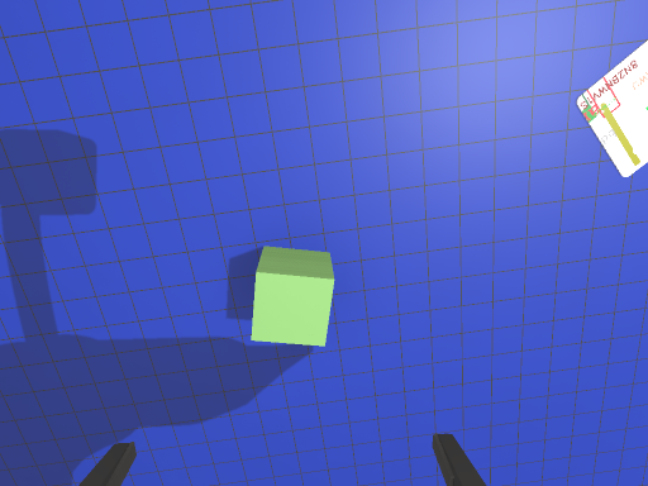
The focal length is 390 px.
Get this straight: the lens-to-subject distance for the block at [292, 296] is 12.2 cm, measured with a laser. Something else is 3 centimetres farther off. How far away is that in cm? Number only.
15.2

